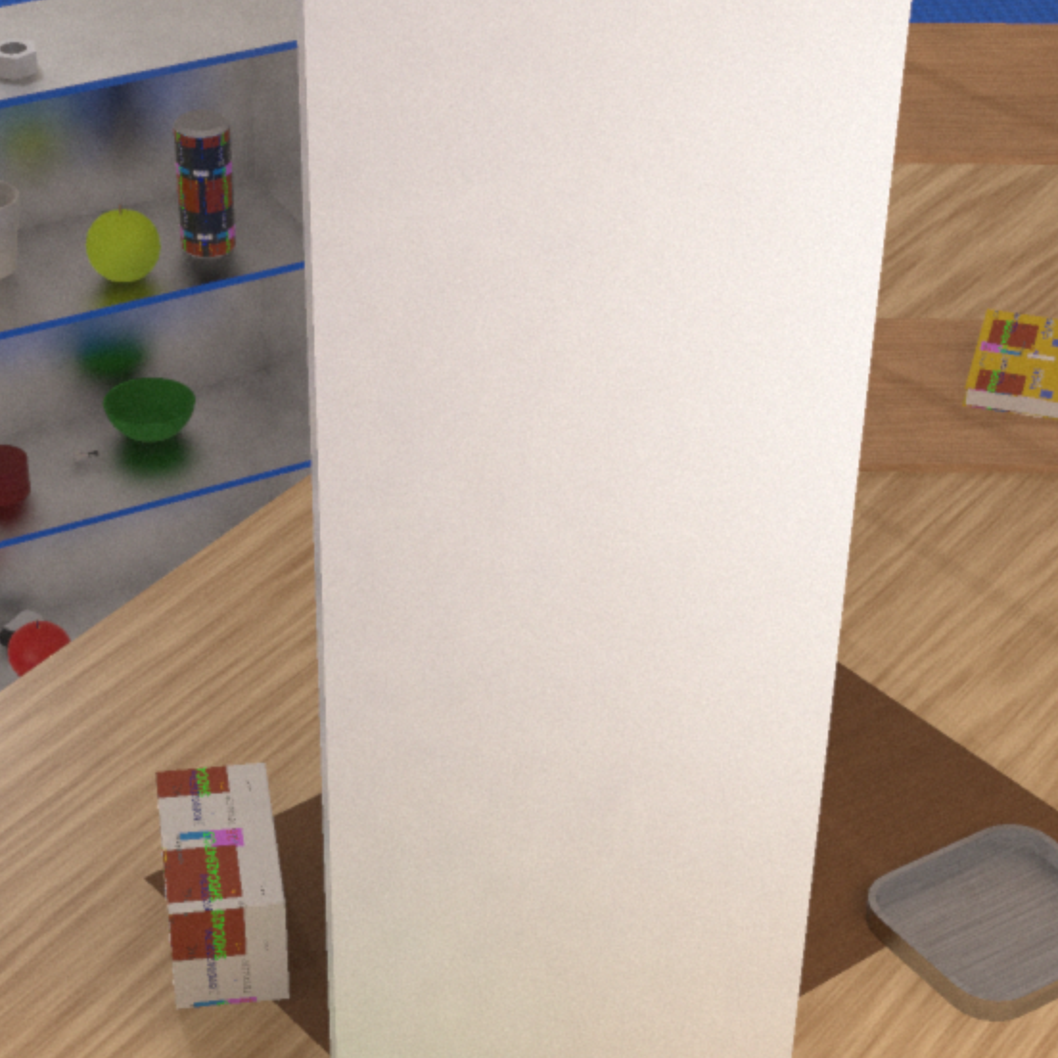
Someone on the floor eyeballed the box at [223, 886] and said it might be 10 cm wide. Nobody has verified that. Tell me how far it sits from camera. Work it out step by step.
True size ≈ 6.3 cm
Edges: (165, 890), (279, 879)
Size in pixels = √((279 − 165)² + (890 − 879)²) = 115 px
Focal length ≈ 2780 px
Distance = focal length × true size / size in pixels = 2780 × 6.3 / 115 = 152.3 cm
